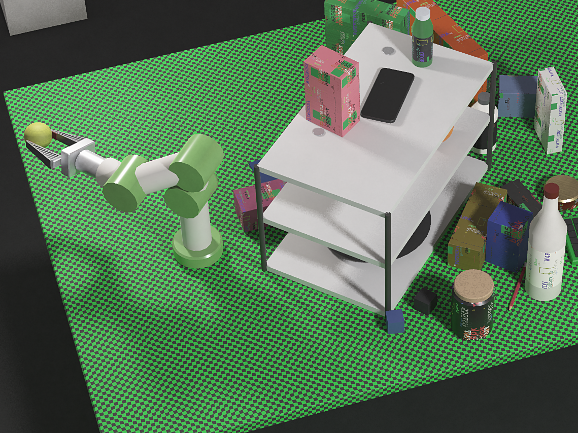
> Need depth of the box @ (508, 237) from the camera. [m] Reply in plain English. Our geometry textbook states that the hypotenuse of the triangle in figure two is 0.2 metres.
The z-distance from the camera to the box @ (508, 237) is 3.84 metres.
